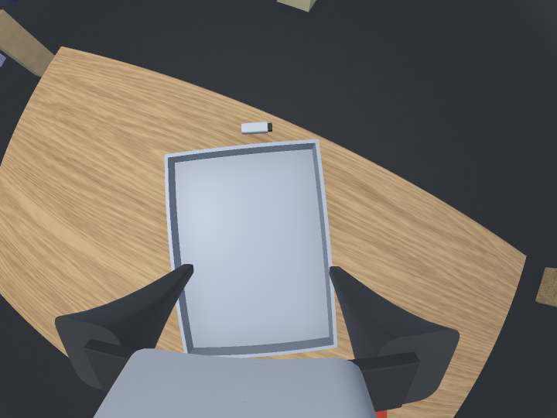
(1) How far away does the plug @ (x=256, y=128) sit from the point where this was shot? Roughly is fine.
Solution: I'd say 0.38 m.
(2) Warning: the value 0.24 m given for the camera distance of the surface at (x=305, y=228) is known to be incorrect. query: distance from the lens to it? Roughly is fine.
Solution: Somewhere near 0.38 m.
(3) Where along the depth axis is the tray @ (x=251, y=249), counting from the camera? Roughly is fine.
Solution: 0.38 m or so.
